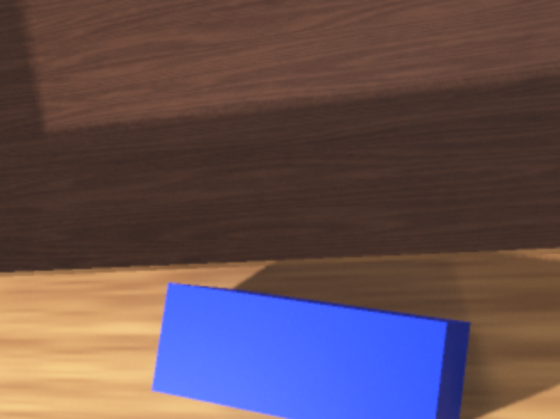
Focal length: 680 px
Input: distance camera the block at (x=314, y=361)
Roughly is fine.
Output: 19 centimeters.
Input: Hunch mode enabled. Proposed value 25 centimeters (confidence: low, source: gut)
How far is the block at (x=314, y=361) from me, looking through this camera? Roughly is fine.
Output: 19 centimeters.
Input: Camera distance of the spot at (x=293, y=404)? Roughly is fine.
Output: 20 centimeters.
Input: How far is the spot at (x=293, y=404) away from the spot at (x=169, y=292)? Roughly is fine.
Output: 5 centimeters.
